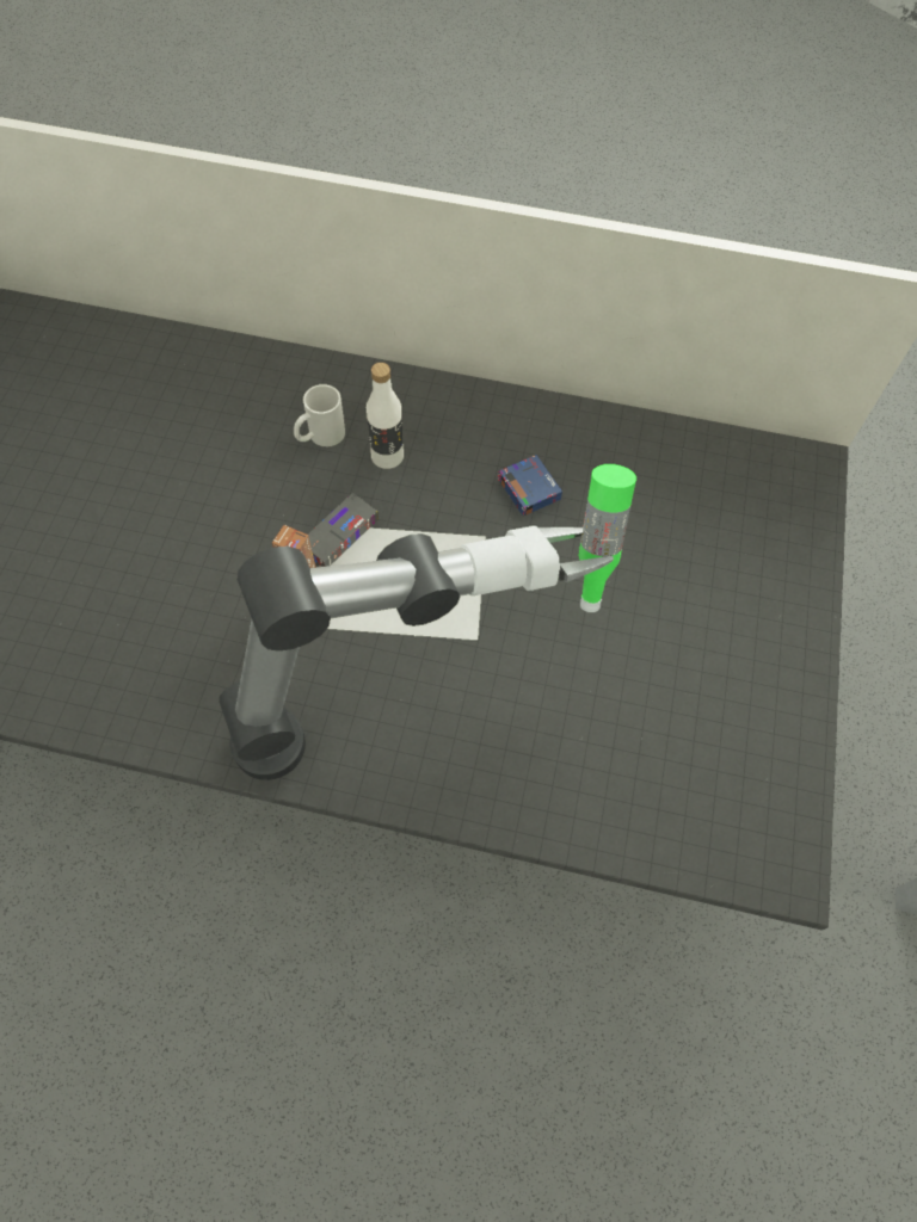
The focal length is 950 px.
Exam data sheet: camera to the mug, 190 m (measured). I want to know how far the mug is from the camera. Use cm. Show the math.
190 m can't be right, so I'll go by the picture.
Real size ≈ 10.5 cm
Edge pixels: (319, 386), (319, 444)
Apparent size = 444 - 386 = 58 px
Depth = focal length × real size / apparent size = 950 × 10.5 / 58 = 172.0 cm
